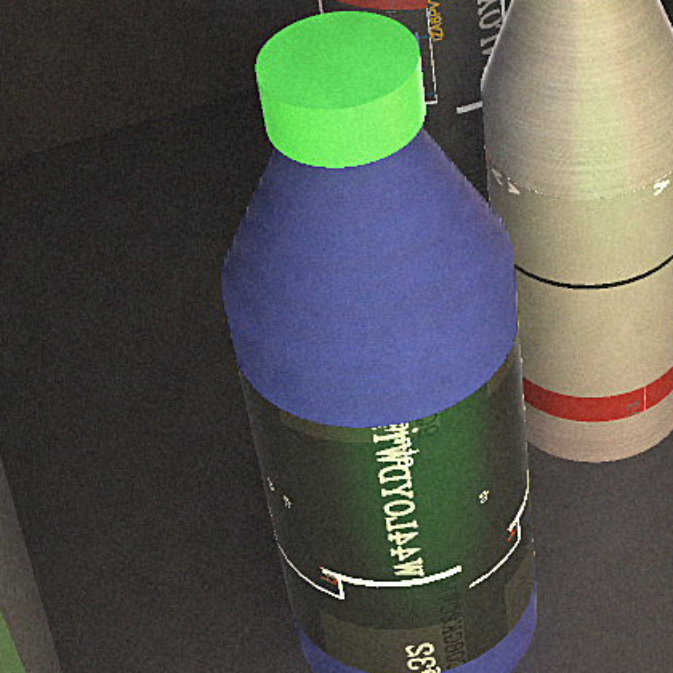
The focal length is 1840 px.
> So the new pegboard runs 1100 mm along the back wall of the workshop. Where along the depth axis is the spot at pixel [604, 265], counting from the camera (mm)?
Around 429 mm
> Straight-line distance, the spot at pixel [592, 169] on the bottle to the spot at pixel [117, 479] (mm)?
Around 161 mm
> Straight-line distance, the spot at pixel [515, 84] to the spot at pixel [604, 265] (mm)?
Around 50 mm
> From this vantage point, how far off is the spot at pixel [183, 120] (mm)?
Around 603 mm
